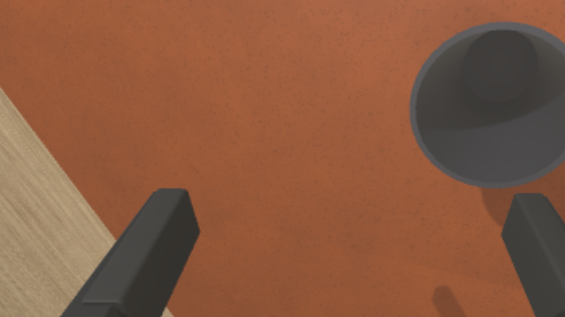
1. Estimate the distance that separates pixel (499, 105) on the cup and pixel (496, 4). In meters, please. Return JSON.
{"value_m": 0.062}
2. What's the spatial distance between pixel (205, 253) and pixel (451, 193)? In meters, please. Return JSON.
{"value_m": 0.297}
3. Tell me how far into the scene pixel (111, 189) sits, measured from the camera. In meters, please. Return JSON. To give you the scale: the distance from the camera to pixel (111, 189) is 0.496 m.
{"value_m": 0.496}
